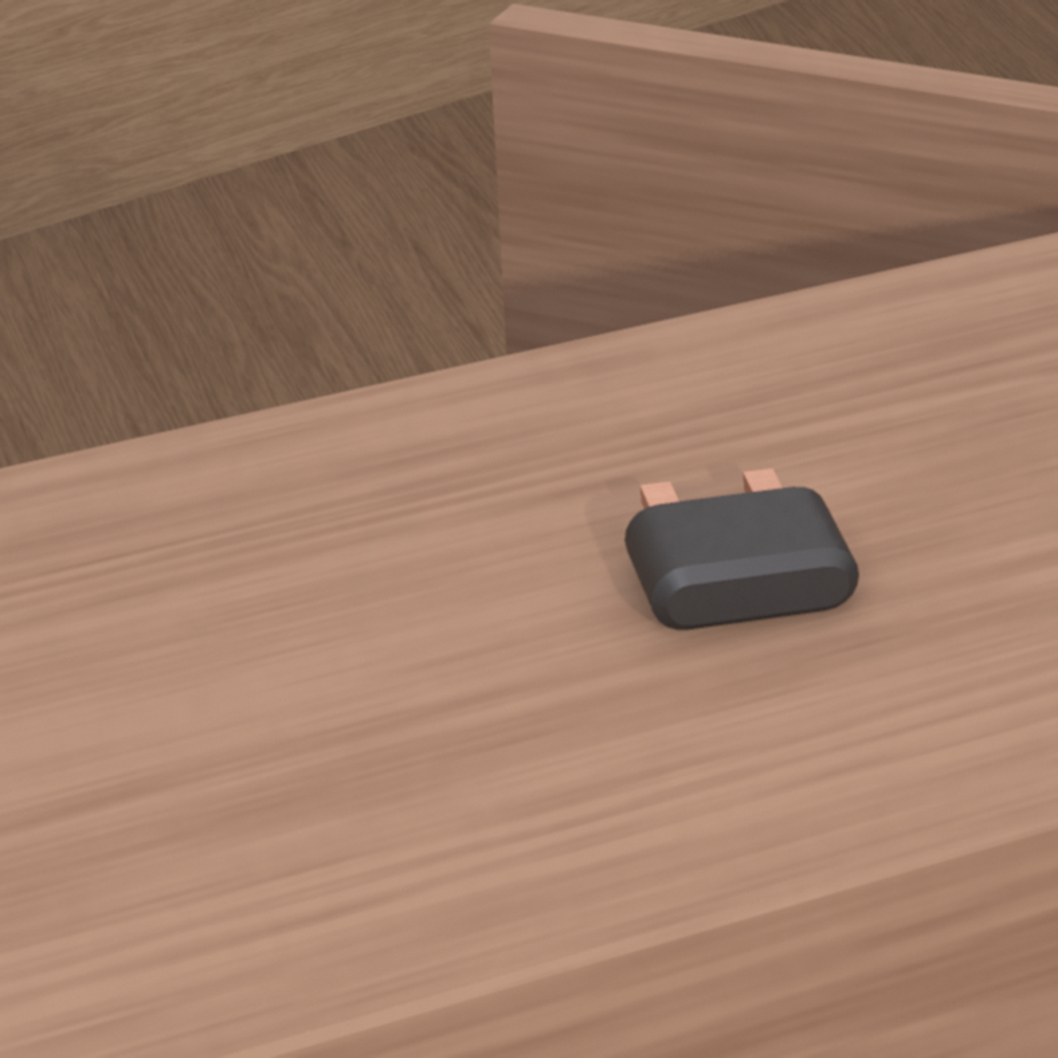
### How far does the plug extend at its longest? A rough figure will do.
4 cm.

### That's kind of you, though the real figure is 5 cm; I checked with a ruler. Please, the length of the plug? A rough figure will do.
5 cm.

